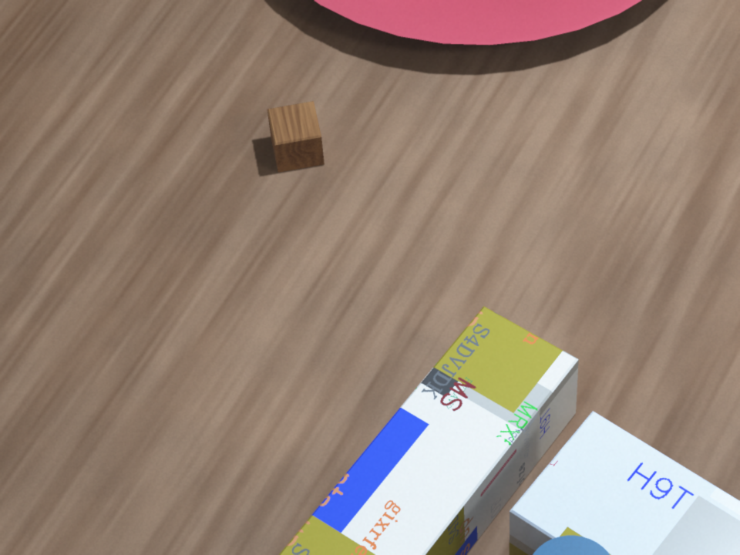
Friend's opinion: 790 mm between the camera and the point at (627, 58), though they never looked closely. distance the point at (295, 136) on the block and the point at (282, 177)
Approx. 22 mm
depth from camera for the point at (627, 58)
Approx. 989 mm
